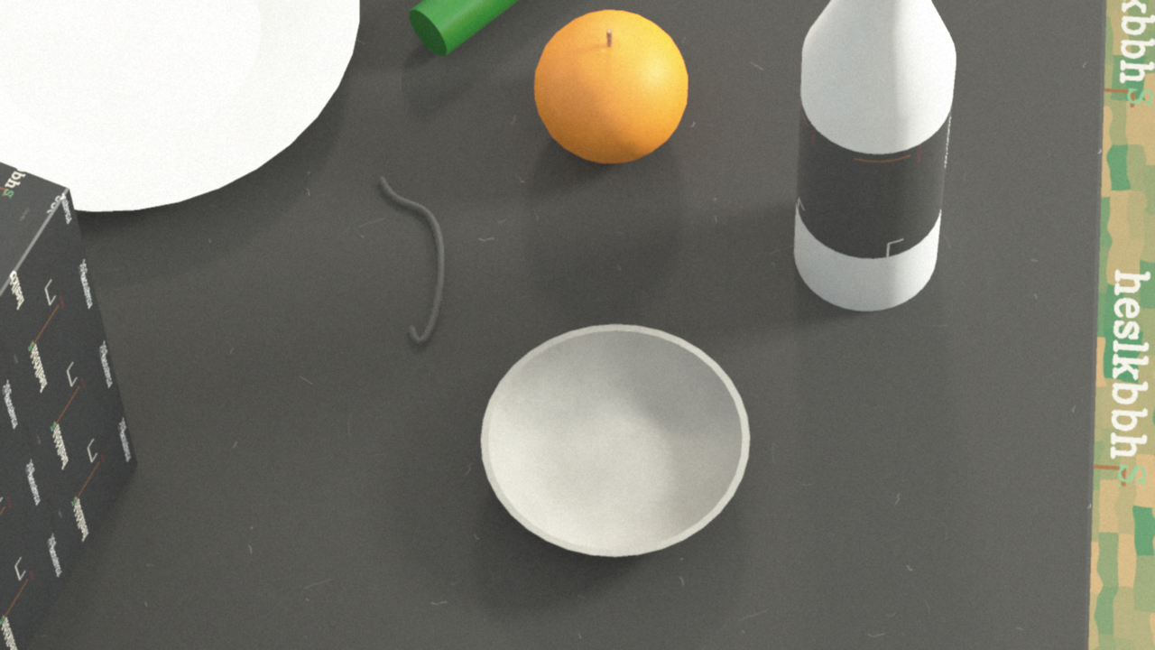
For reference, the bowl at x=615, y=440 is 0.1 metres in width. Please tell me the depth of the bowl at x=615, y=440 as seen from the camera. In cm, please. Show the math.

Real size: about 10.0 cm (as stated)
Edges: (481, 452), (748, 428)
Size in pixels = sqrt((748 - 481)^2 + (452 - 428)^2) = 268 px
Focal length: about 3800 px
Depth = focal length * real size / size in pixels = 3800 * 10.0 / 268 = 141.8 cm
